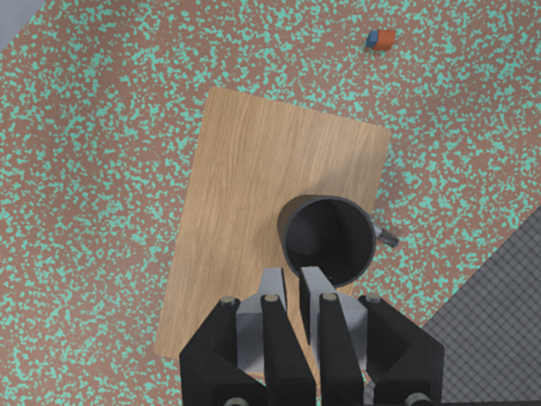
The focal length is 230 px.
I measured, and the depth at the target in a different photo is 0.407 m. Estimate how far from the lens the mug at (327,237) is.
~0.312 m.

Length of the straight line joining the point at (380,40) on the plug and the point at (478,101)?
~0.163 m.

